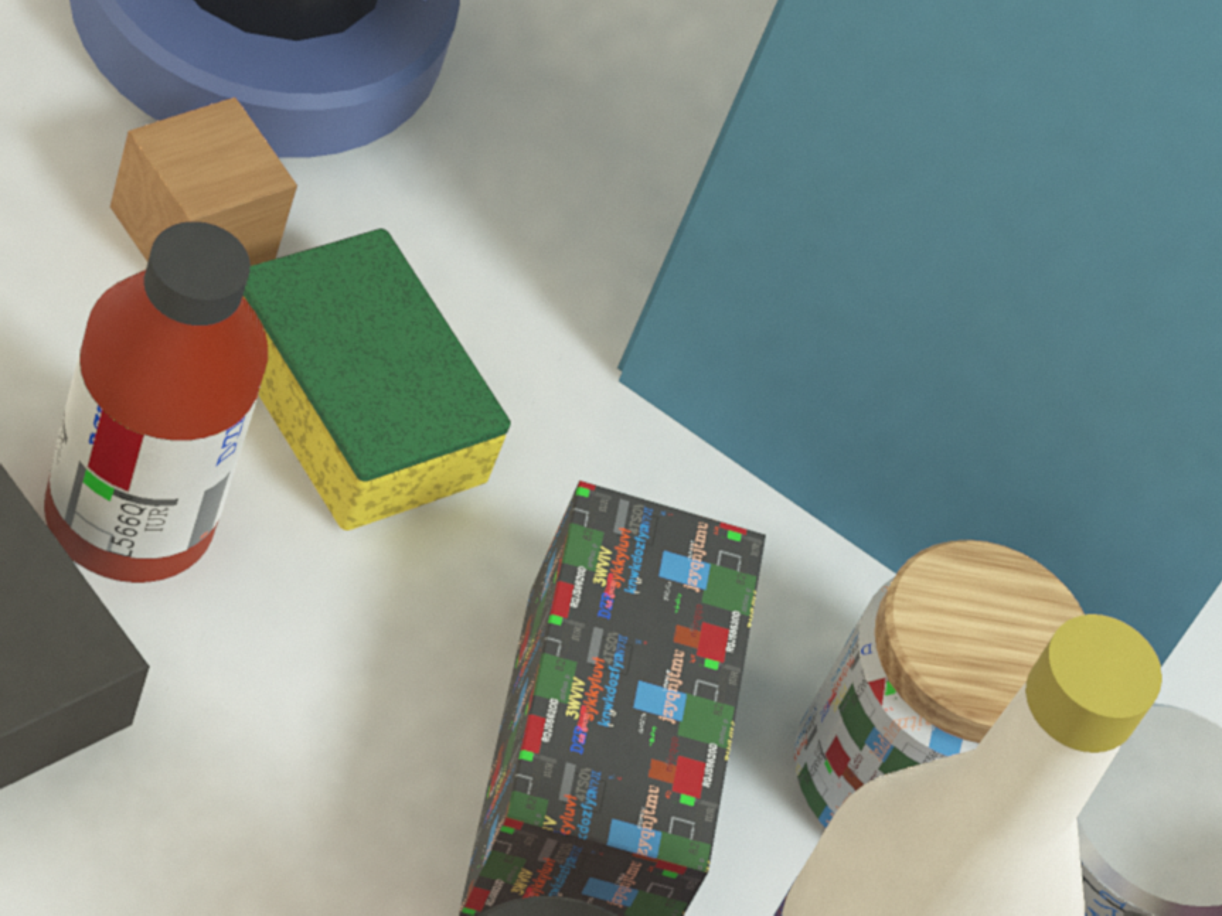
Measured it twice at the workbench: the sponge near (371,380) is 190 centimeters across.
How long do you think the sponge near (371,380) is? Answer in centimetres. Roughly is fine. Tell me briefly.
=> About 10 centimeters.
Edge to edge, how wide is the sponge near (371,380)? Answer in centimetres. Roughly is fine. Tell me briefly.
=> That 190 centimeters doesn't fit this picture. I'd estimate 7 centimeters.
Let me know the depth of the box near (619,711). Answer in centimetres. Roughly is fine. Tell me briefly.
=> 111 centimeters, roughly.
